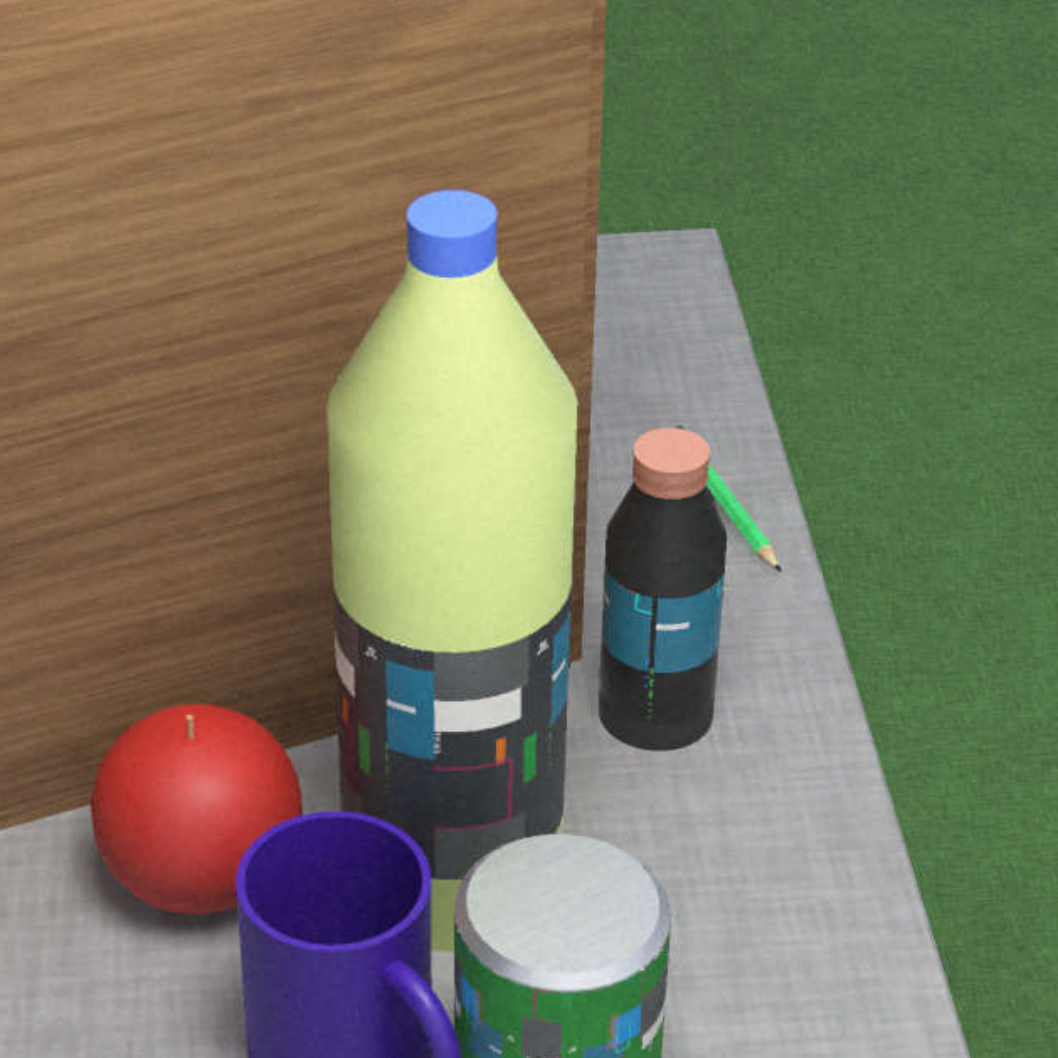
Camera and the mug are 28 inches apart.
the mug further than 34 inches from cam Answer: no
